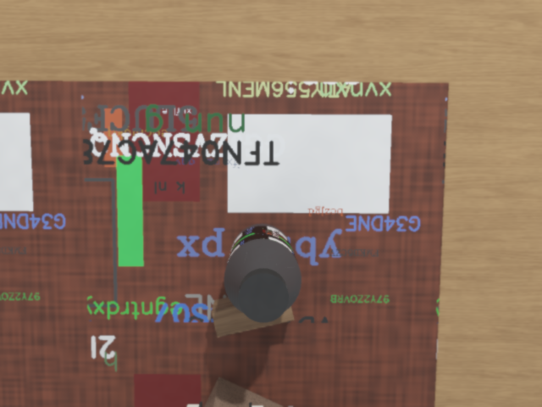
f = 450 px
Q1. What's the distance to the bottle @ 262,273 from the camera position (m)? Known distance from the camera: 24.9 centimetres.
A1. 0.249 meters.

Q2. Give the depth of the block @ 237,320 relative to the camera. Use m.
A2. Around 0.347 meters.

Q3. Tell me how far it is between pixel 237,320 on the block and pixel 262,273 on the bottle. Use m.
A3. Around 0.112 meters.

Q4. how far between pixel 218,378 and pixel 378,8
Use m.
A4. Around 0.903 meters.

